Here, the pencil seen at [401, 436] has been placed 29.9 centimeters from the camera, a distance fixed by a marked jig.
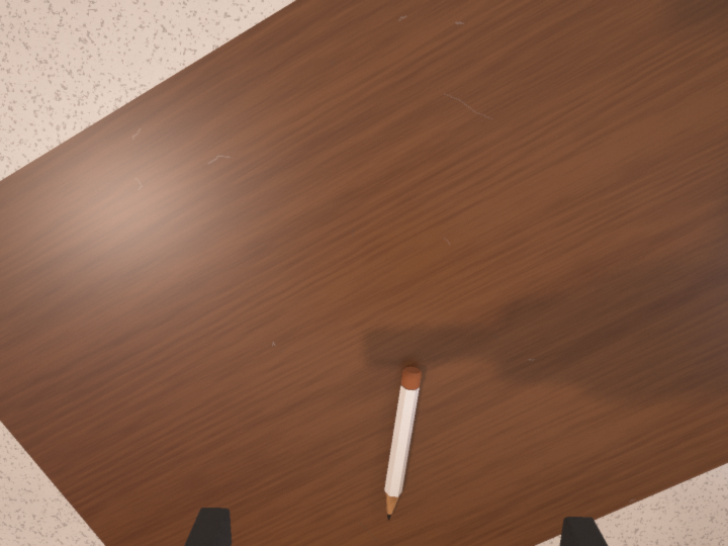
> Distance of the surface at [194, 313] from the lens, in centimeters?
around 28.8 cm
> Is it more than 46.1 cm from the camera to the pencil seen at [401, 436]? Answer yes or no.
no
